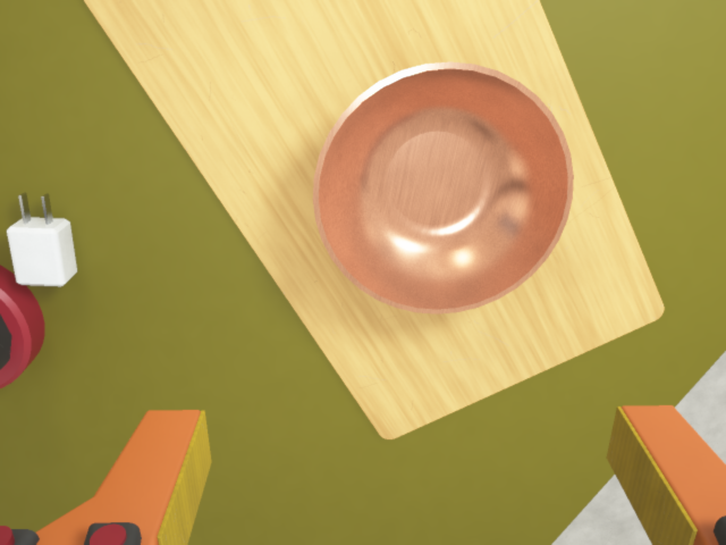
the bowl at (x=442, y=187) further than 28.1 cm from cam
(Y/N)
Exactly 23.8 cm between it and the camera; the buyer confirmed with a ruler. N
